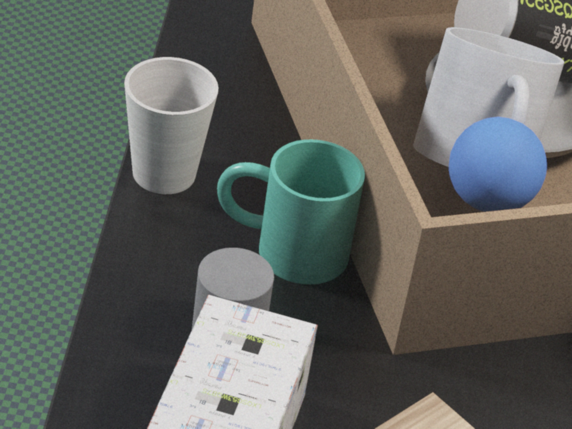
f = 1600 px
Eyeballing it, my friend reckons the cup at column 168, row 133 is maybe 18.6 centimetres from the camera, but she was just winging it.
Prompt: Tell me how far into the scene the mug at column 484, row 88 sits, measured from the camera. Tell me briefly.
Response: That's 115.4 centimetres.

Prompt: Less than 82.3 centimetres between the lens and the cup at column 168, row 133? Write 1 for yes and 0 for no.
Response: 0

